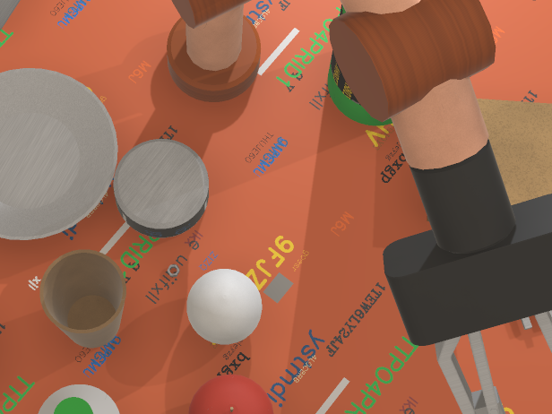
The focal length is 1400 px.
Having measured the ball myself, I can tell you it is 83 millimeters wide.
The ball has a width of 83 millimeters.
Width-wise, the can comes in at 111 millimeters.
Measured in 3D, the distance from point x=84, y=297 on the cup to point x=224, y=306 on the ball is 185 millimeters.
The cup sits 1645 millimeters from the camera.
